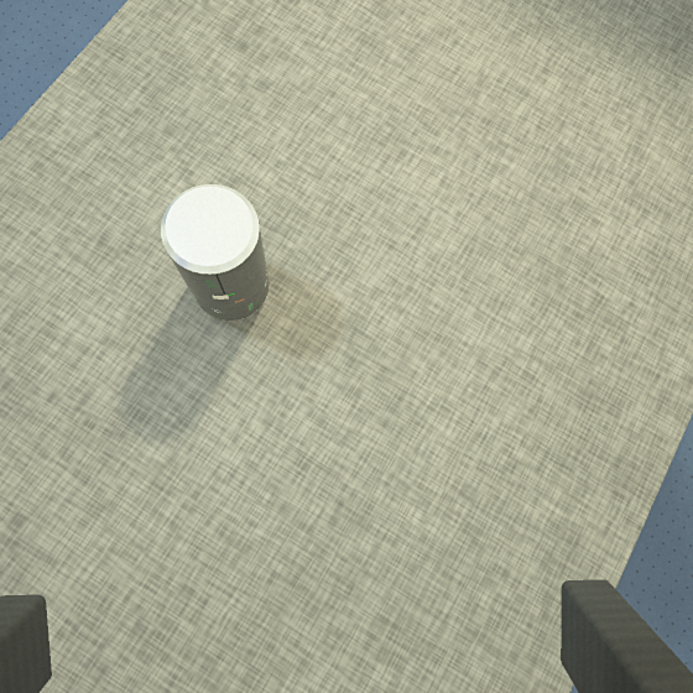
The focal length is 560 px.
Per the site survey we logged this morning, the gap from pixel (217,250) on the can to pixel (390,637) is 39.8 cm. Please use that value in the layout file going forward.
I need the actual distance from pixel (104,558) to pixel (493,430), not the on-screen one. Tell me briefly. 40.9 cm
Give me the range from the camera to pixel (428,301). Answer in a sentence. That's 62 cm.
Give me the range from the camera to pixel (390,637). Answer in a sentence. The camera is 53.8 cm from pixel (390,637).
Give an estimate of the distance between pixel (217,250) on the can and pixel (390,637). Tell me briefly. 39.8 cm, as you mentioned.
